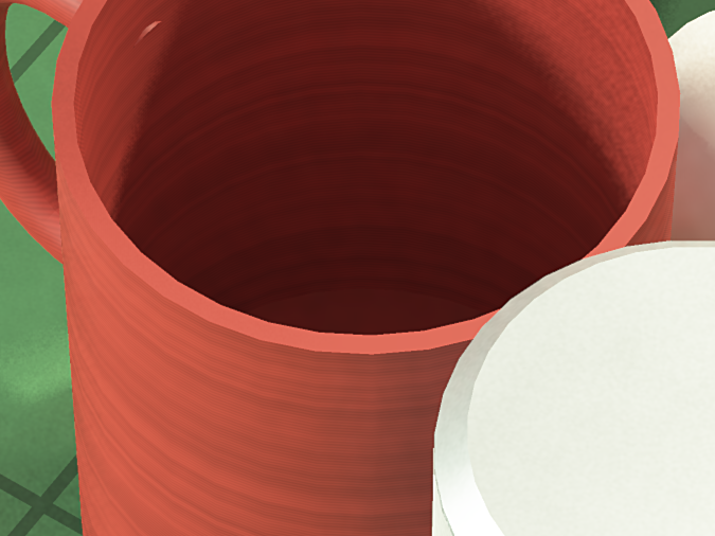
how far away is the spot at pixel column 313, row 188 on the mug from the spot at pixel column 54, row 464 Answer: 5.7 centimeters
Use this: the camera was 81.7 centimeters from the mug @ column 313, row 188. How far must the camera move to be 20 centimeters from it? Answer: 61.7 centimeters
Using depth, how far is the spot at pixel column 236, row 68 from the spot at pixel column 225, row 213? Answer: 3.3 centimeters
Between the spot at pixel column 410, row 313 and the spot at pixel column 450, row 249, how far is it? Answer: 1.5 centimeters
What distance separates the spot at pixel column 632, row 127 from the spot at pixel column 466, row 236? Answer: 6.5 centimeters
